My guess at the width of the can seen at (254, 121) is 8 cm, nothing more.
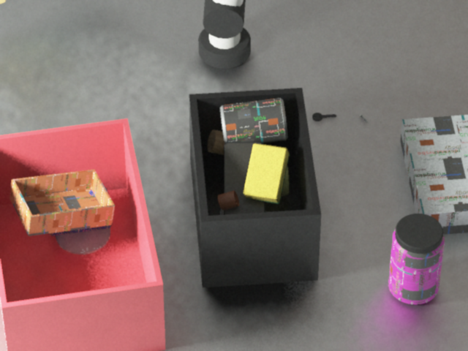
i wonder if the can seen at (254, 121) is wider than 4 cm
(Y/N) Y
